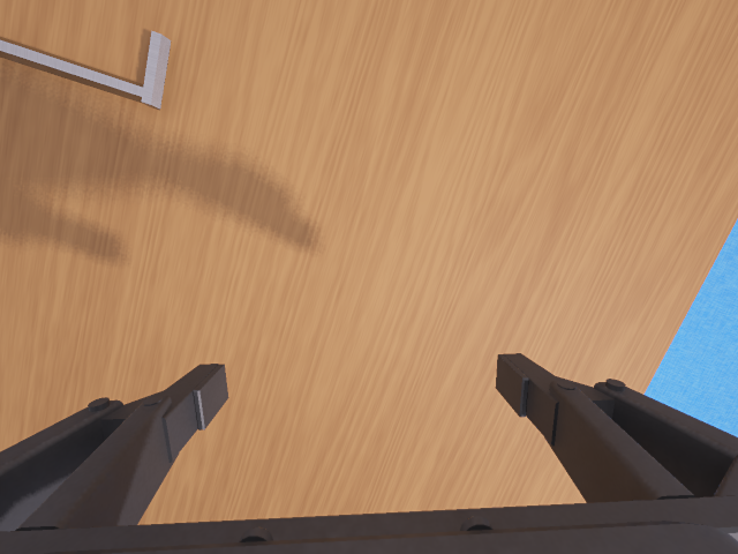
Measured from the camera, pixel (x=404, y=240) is 188 mm away.
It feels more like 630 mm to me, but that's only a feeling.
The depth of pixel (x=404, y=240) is 188 mm.
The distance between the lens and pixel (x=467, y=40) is 168 mm.
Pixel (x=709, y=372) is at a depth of 1397 mm.
